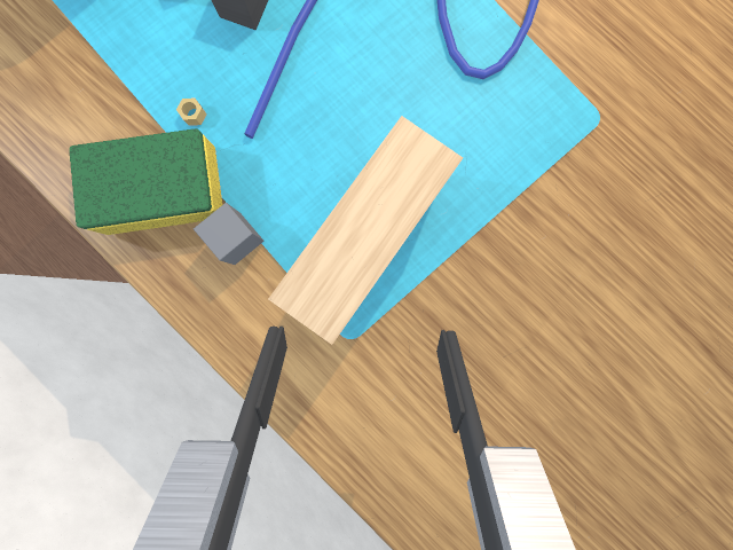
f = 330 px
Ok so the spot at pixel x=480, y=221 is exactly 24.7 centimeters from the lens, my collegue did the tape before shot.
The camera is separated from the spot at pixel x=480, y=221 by 24.7 centimeters.
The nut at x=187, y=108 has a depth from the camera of 24.5 centimeters.
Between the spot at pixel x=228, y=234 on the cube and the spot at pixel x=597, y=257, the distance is 26.8 centimeters.
